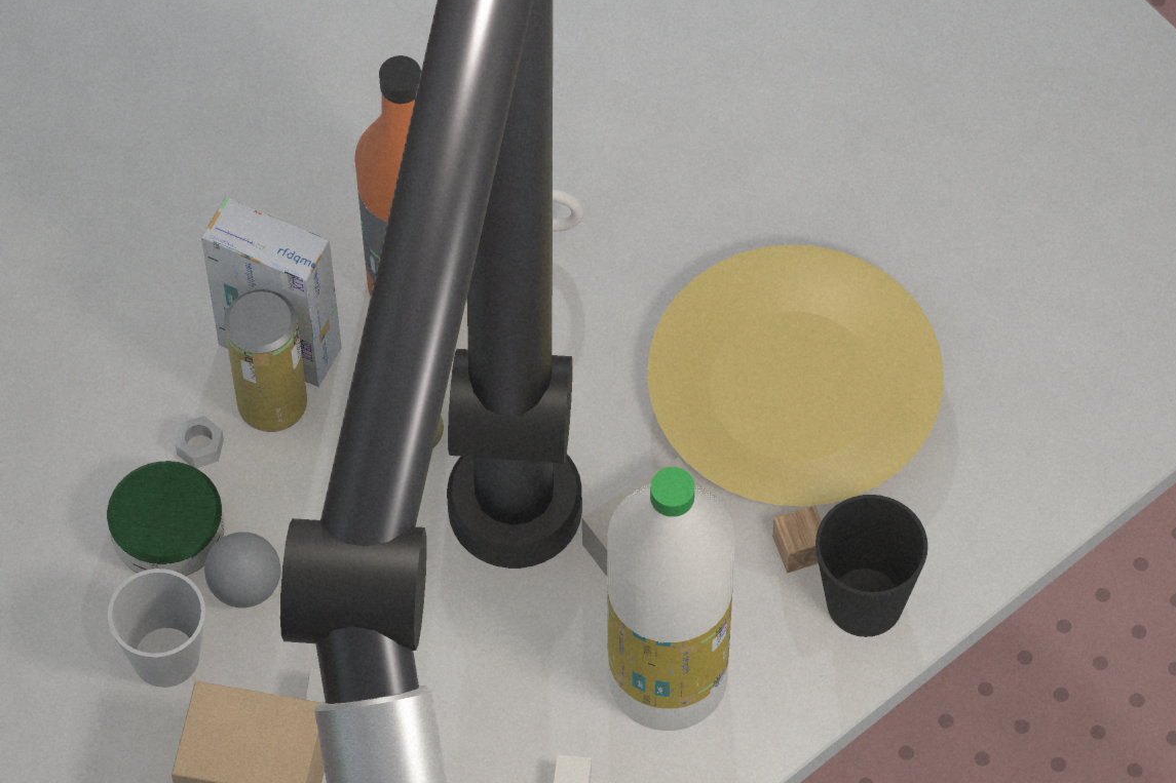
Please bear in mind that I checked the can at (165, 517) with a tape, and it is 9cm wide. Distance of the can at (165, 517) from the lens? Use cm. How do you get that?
Actual size ≈ 9.0 cm (given)
Edge pixels: (107, 518), (223, 518)
Apparent size = 223 - 107 = 116 px
Focal length ≈ 4470 px
Depth = focal length · actual size / apparent size = 4470 · 9.0 / 116 = 346.8 cm
